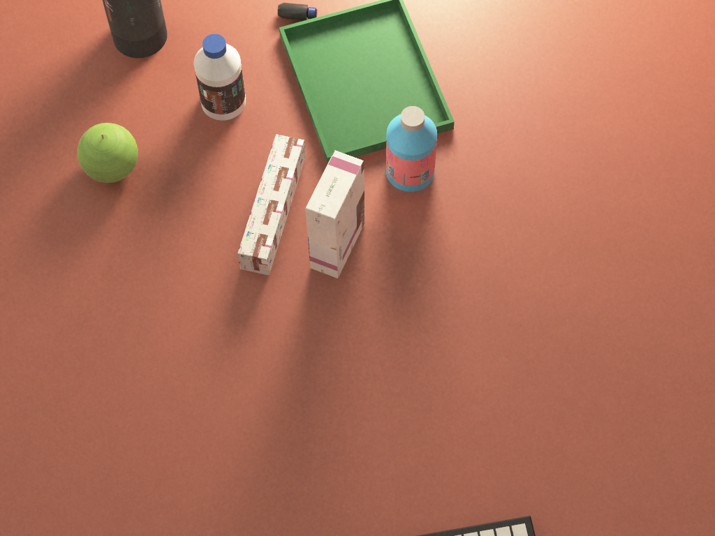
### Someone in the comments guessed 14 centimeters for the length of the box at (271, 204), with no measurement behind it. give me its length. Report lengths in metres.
0.19 metres

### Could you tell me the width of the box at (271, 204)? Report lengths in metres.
0.05 metres

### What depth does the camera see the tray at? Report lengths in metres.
2.02 metres

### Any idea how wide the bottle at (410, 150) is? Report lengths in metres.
0.06 metres

